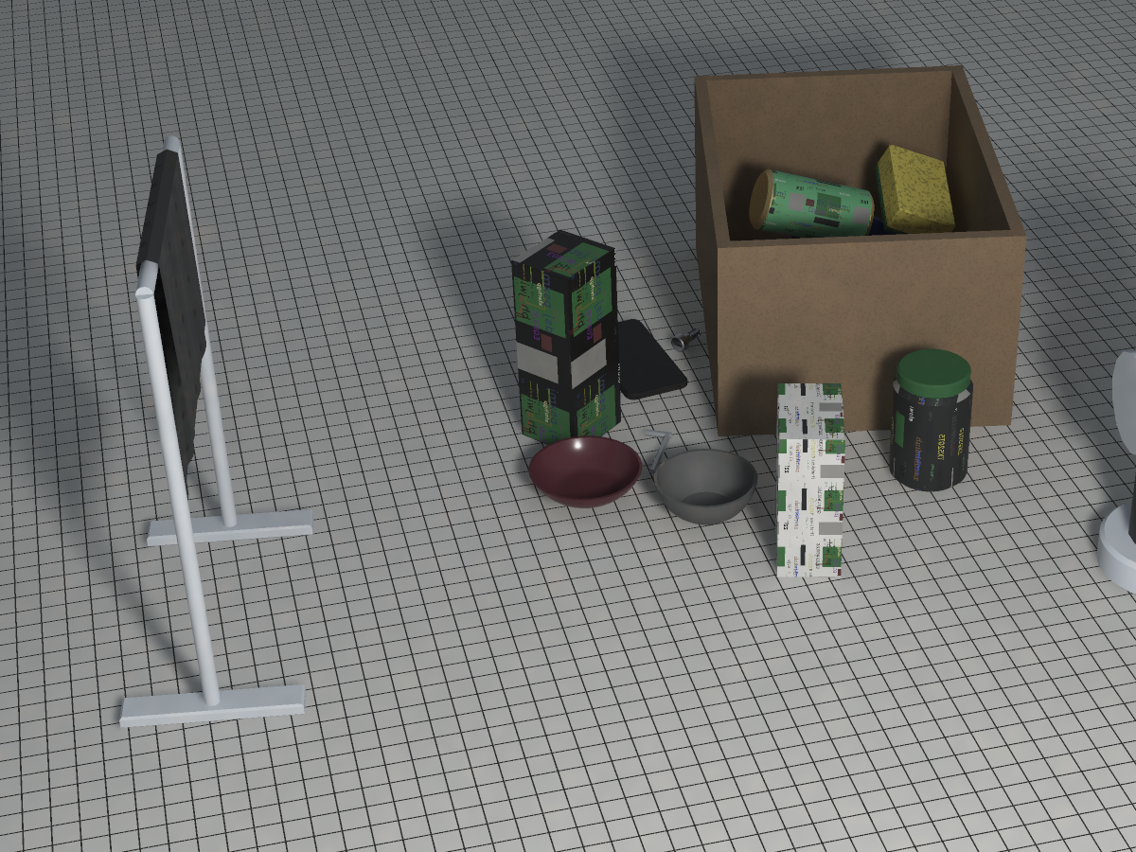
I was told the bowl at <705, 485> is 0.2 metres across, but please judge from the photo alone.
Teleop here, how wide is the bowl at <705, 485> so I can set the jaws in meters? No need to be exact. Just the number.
0.1
